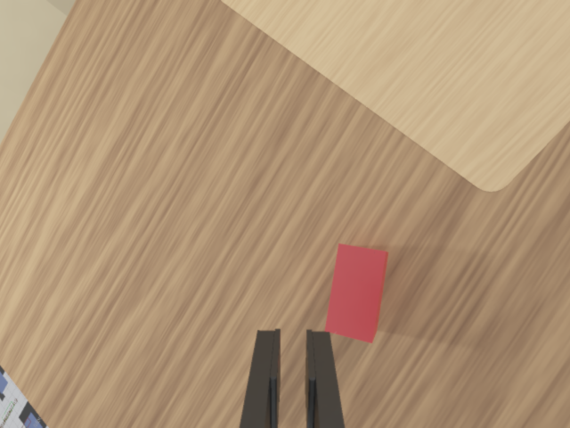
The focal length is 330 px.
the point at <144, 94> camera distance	33.2 cm
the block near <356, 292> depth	20.5 cm
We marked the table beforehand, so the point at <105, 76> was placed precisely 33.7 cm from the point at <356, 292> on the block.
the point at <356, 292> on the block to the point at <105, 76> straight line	33.7 cm
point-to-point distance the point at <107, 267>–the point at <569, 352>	36.2 cm
